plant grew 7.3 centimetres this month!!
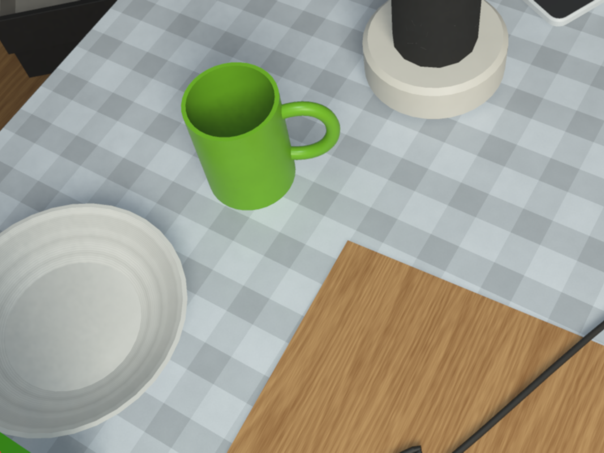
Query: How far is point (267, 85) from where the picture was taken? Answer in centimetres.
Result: 56.3 cm
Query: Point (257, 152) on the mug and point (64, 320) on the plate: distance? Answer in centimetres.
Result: 17.6 cm
